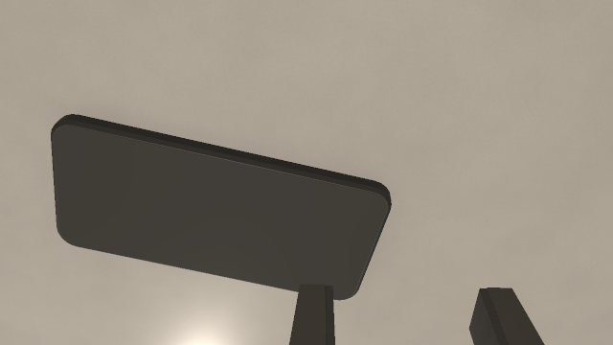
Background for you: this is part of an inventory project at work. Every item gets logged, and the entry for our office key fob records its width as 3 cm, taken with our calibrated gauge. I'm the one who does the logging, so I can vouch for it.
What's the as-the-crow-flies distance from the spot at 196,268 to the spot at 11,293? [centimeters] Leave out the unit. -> 11.3
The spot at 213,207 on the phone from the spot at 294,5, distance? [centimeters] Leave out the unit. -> 9.4
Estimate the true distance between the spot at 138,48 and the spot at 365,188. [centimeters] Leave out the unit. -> 10.6
